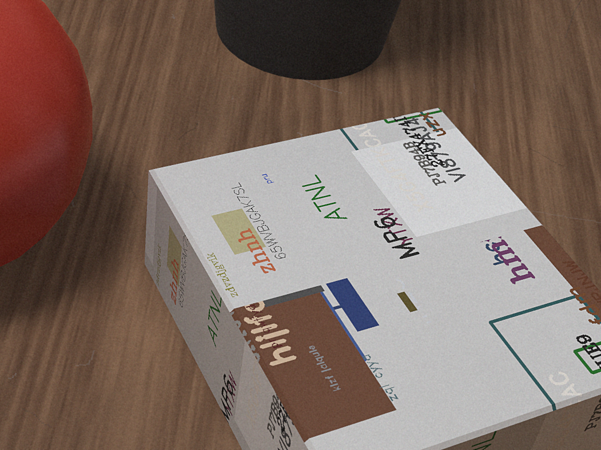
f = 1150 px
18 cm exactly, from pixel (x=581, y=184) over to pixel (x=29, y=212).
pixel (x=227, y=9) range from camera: 38.3 cm
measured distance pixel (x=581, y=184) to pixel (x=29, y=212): 18 cm
